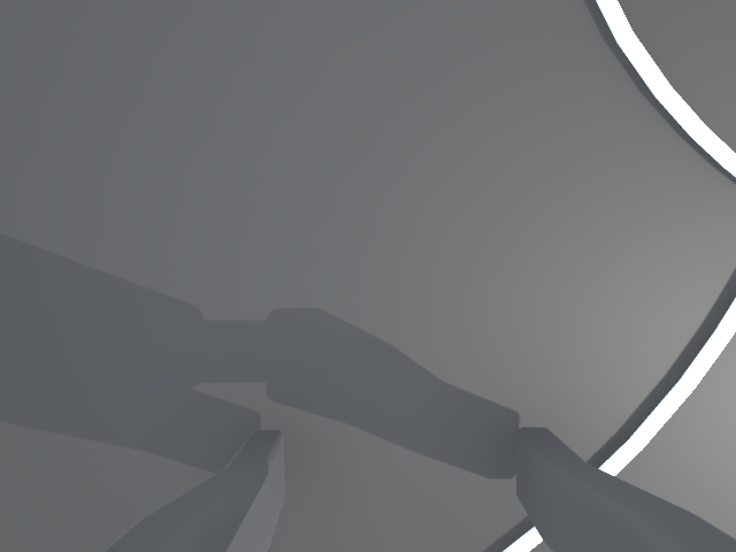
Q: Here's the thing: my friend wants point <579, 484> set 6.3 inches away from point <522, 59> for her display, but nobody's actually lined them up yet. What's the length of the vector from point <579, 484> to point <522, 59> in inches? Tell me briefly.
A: Straight-line distance, point <579, 484> to point <522, 59>: 4.5 inches.
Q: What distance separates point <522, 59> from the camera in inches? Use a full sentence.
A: The range from the camera to point <522, 59> is 5.4 inches.
